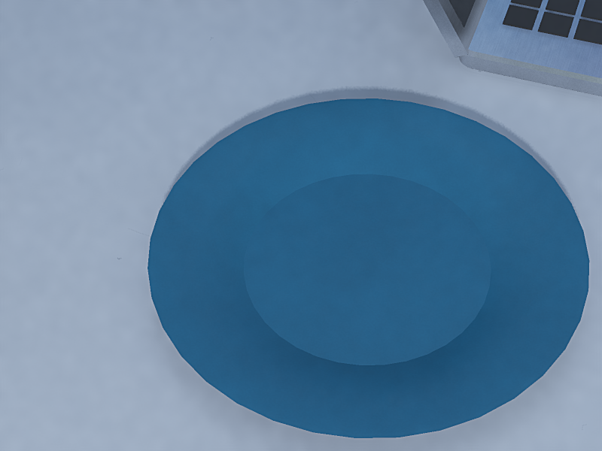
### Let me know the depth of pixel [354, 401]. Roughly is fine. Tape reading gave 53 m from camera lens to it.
Roughly 53 cm. The 53 m figure must have the wrong number or unit.

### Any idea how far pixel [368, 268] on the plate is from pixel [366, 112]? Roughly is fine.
Around 9 cm

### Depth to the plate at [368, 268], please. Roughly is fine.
Around 59 cm

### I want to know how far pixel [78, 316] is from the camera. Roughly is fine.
Around 58 cm

